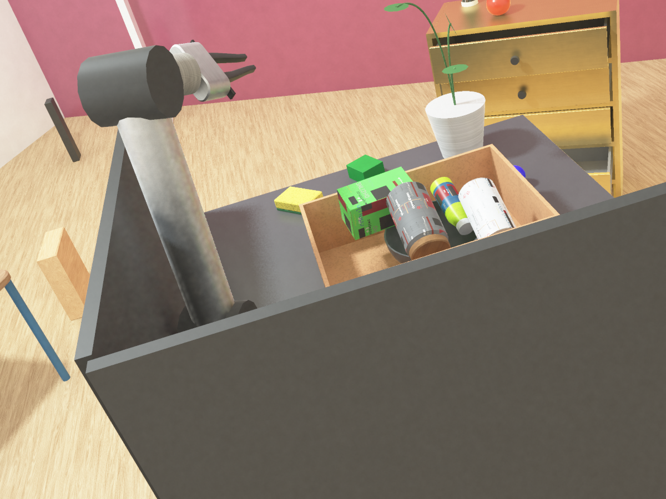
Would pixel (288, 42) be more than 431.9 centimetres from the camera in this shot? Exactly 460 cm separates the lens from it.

yes

